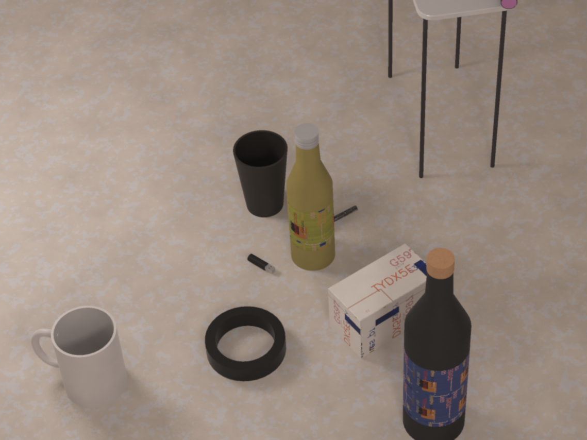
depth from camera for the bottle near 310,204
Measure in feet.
6.1 ft

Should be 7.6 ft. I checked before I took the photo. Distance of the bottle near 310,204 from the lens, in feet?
7.6 ft

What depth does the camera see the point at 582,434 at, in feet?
7.2 ft

